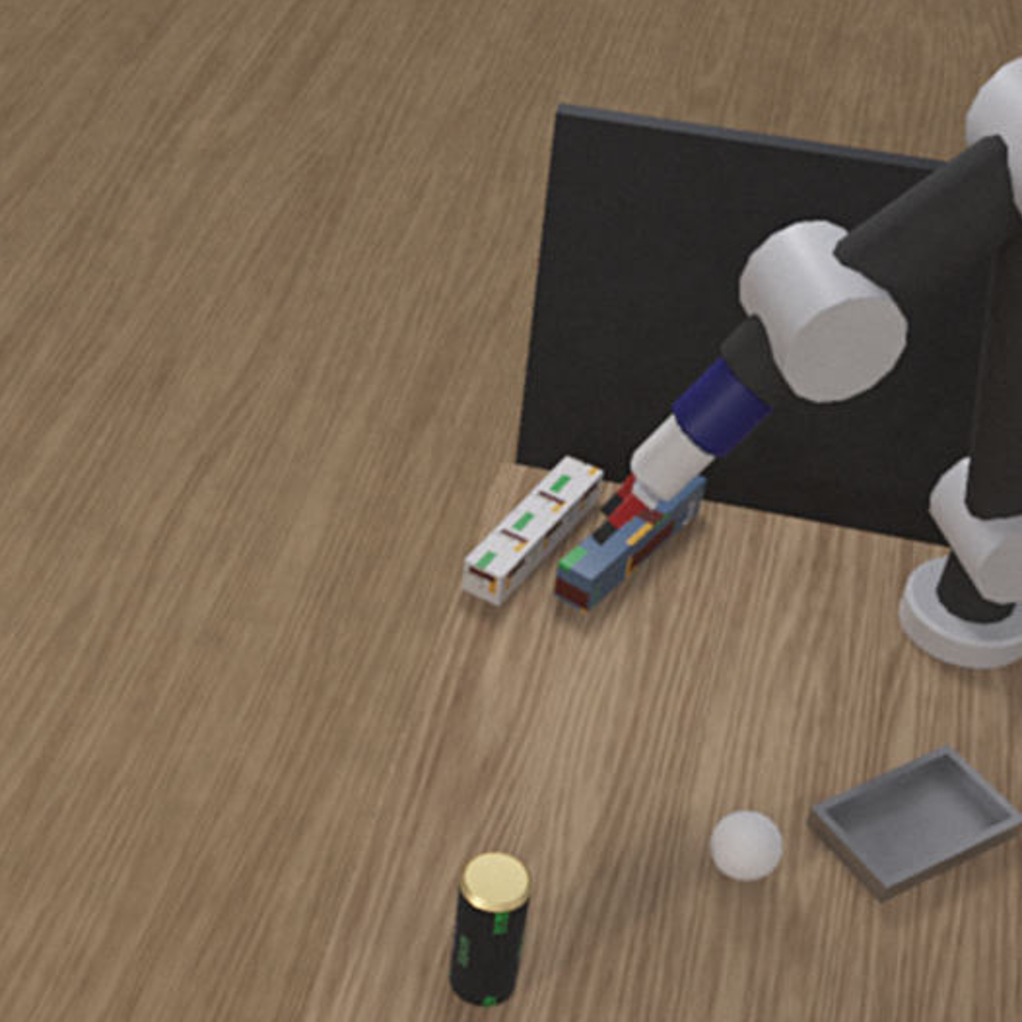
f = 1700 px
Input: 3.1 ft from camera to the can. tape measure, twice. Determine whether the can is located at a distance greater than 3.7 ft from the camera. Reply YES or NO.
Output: NO.
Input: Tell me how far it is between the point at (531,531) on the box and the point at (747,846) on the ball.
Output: 1 ft.
